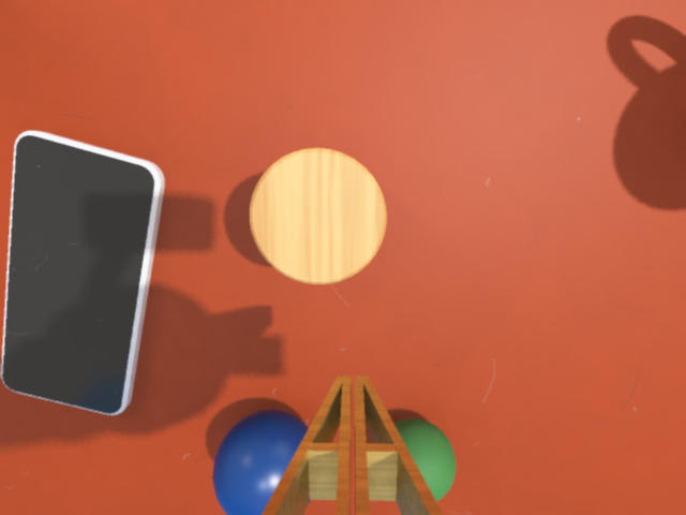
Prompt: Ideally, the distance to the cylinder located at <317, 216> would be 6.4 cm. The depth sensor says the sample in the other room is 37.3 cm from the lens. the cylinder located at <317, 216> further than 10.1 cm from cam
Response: yes

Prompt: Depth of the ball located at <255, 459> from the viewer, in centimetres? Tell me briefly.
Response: The ball located at <255, 459> sits about 18.6 cm away.

